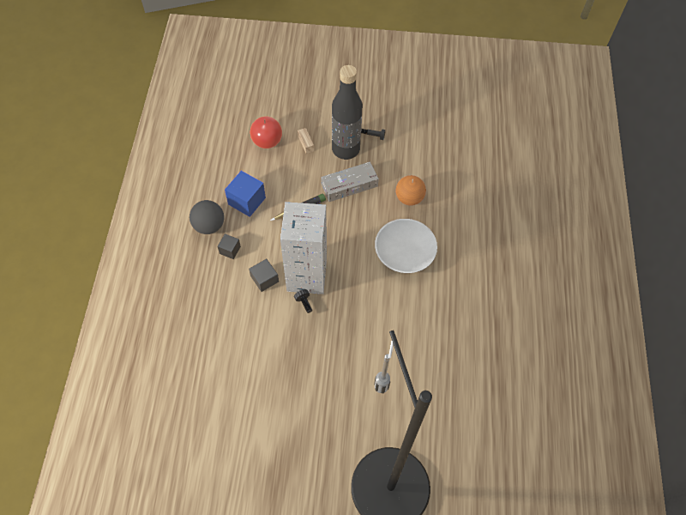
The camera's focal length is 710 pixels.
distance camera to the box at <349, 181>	143.3cm
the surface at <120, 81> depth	259.5cm
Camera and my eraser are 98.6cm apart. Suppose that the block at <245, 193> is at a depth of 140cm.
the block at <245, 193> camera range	140cm
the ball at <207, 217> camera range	136.5cm
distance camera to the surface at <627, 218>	145.1cm
